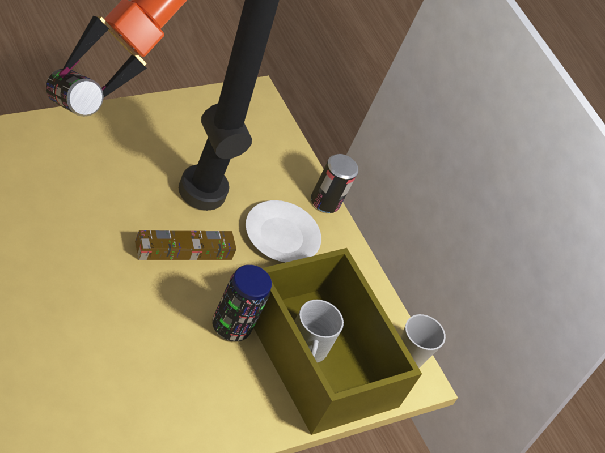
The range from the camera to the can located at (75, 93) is 241 cm.
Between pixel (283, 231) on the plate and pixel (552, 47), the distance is 211 cm.
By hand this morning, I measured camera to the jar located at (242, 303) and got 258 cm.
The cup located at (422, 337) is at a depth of 277 cm.
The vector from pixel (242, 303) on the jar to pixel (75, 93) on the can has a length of 49 cm.
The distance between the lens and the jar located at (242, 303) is 258 cm.
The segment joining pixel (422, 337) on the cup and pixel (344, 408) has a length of 28 cm.
